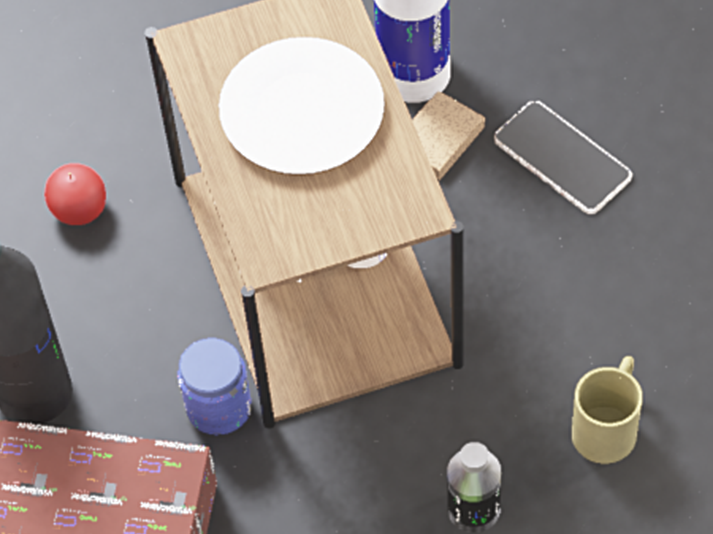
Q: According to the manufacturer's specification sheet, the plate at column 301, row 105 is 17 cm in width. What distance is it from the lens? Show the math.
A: Real size = 17.0 cm (as stated)
Edge pixels: (221, 105), (382, 105)
Apparent size = 382 - 221 = 161 px
Focal length ≈ 2270 px
Distance from the camera = focal length × real size / apparent size = 2270 × 17.0 / 161 = 239.7 cm
